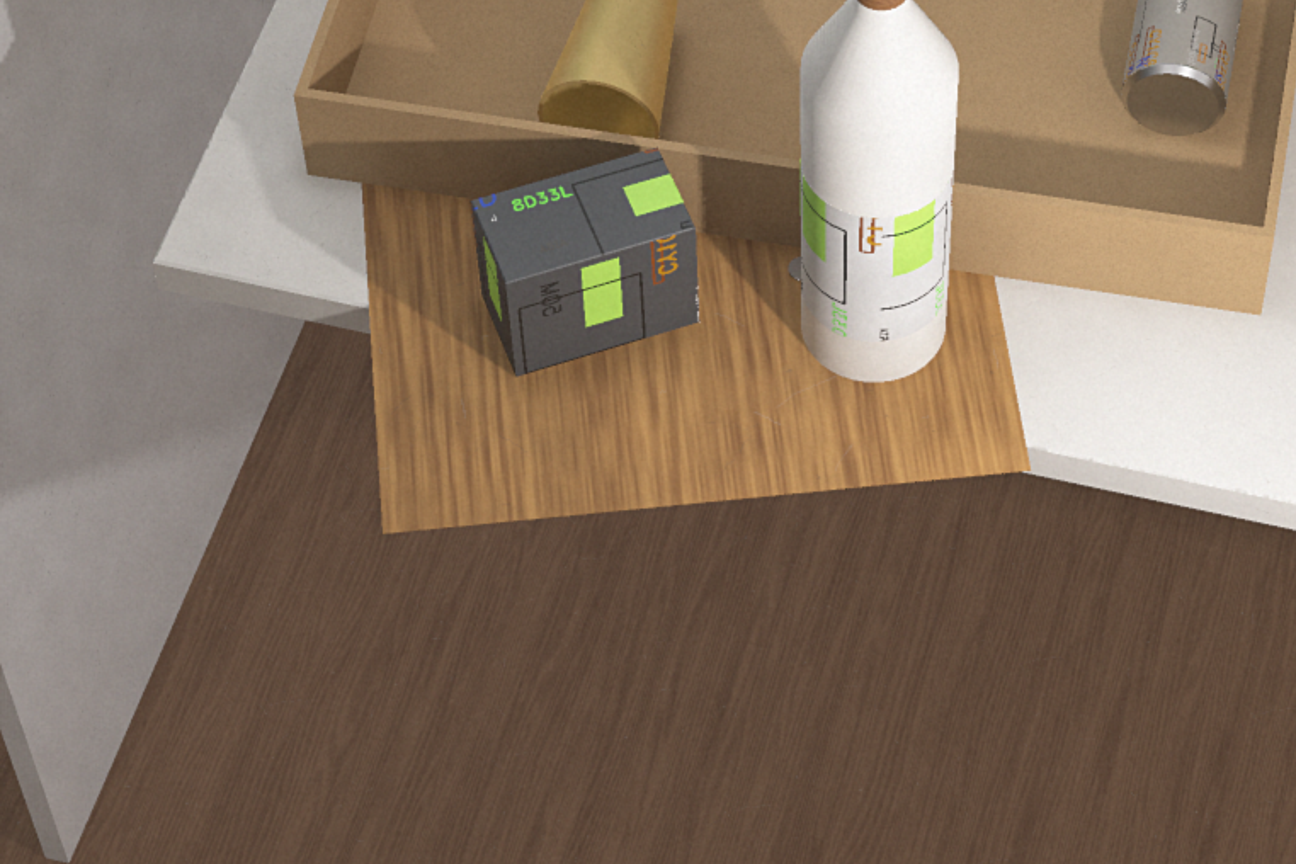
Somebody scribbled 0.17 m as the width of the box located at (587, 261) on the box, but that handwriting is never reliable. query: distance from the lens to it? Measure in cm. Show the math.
Actual span ≈ 13.8 cm
Endpoints: (481, 292), (694, 228)
Apparent span = √((694 − 481)² + (292 − 228)²) = 222 px
Focal length ≈ 3580 px
Depth = focal length × actual span / apparent span = 3580 × 13.8 / 222 = 222.5 cm
